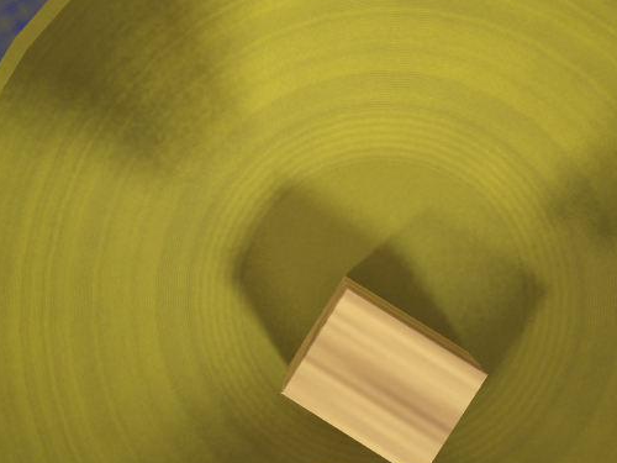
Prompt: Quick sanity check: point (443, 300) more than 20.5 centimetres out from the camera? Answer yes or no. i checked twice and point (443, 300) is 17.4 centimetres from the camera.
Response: no

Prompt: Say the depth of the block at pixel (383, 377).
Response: around 15.2 centimetres

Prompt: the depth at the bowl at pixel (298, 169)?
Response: around 17.3 centimetres

